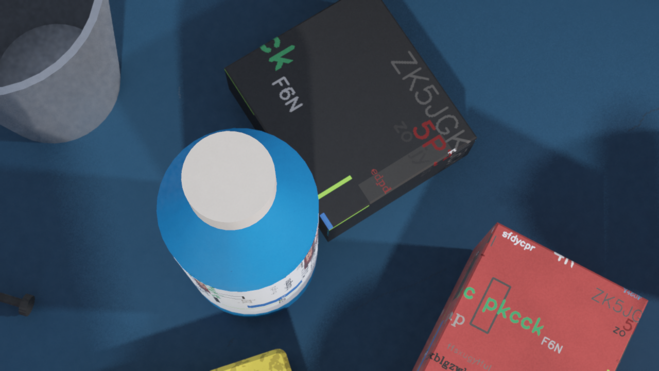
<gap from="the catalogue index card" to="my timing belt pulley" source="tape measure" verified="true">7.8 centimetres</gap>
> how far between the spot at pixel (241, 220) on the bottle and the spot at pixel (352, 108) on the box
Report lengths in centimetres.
14.2
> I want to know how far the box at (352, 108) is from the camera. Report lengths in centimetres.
46
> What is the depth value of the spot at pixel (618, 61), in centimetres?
50
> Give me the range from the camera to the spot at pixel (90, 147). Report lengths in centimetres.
48.6
